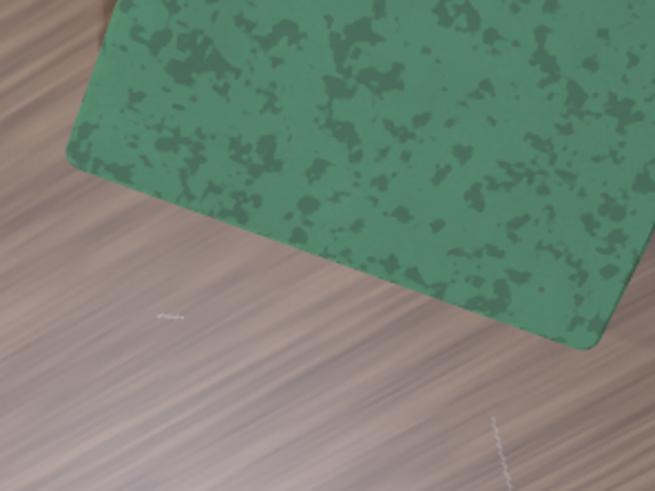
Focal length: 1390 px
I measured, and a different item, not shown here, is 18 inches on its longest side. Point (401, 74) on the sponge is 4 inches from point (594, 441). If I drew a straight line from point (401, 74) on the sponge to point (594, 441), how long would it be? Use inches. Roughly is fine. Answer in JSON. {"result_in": 4}
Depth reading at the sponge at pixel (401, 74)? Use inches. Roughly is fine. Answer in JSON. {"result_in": 9}
